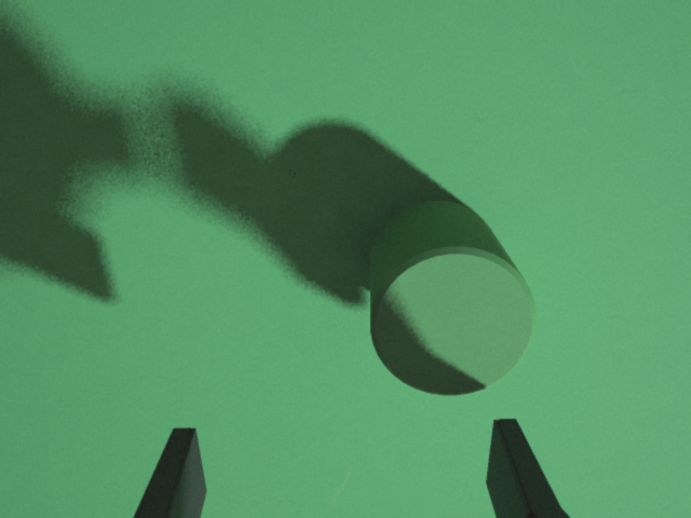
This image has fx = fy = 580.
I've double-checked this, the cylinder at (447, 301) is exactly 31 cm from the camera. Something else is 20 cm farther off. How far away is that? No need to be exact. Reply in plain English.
That comes to 51 cm.

